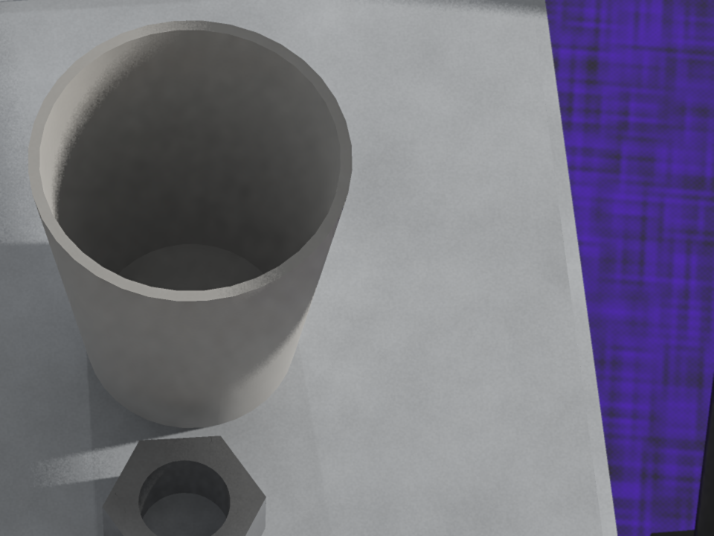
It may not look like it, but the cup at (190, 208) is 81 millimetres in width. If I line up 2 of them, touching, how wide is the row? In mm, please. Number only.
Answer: 162
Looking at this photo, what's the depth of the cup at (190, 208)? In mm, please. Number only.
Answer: 1160
